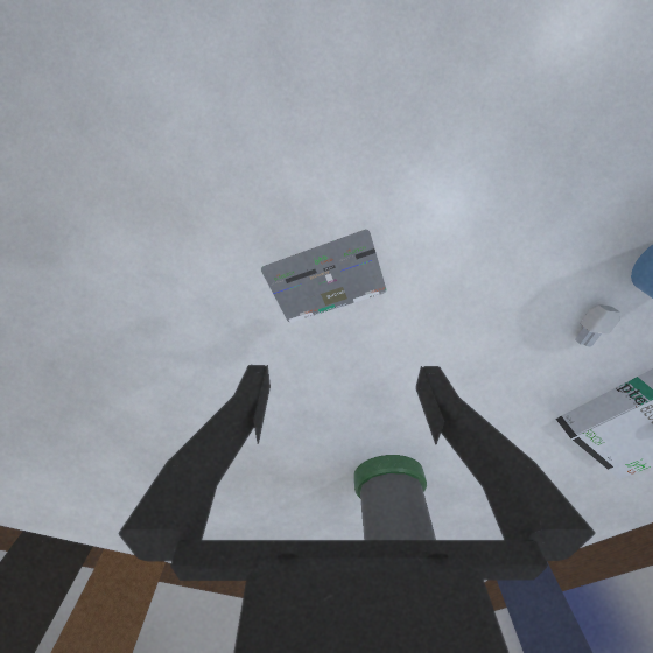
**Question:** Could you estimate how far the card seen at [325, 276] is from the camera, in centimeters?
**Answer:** roughly 23.3 centimetres

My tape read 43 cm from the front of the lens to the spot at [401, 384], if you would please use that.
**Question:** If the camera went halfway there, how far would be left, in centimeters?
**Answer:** 21.5 centimetres

